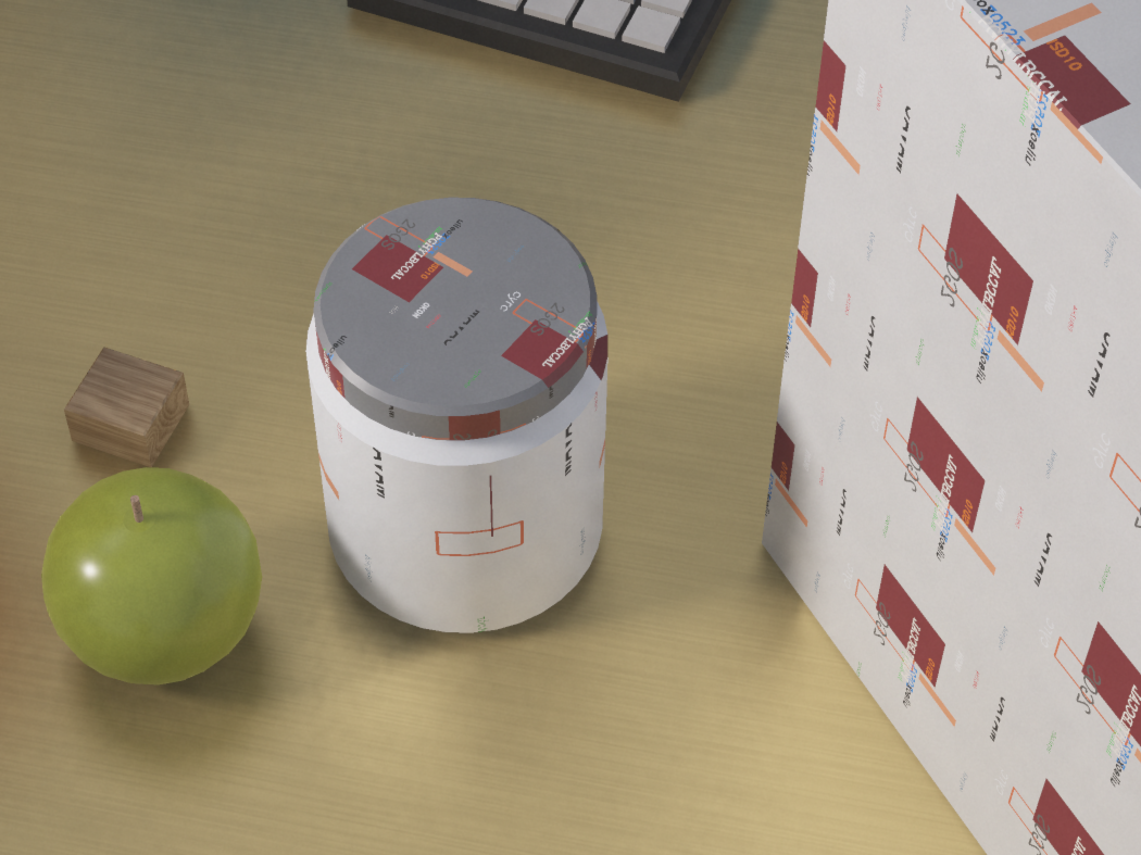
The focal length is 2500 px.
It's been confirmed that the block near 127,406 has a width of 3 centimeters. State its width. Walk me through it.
Actual size: about 3.0 cm (given)
No estimate is needed, so the answer is 3.0 cm.
